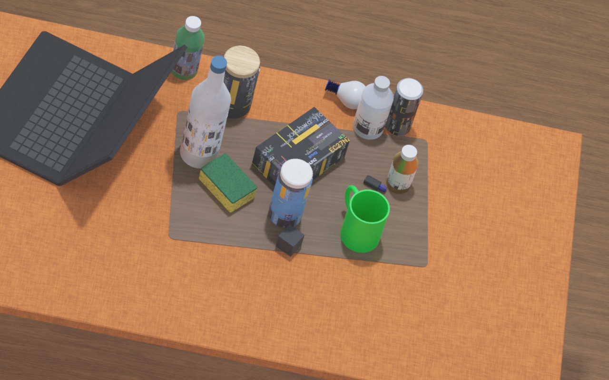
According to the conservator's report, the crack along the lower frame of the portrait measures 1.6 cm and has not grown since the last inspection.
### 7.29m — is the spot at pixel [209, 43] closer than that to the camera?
Yep.

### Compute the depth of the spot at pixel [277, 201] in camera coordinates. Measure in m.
4.72

